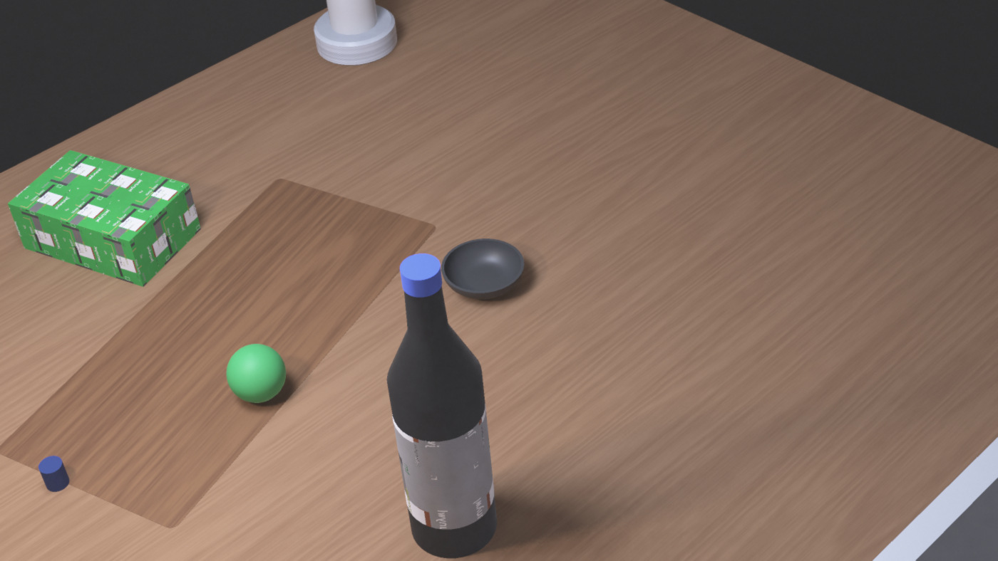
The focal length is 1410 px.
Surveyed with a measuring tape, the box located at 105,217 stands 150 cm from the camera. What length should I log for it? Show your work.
Distance = 150.0 cm (given)
Endpoints: (23, 190), (187, 242)
Apparent size = √((187 - 23)² + (242 - 190)²) = 172 px
True size = distance × apparent size / focal length = 150.0 × 172 / 1410 = 18.3 cm
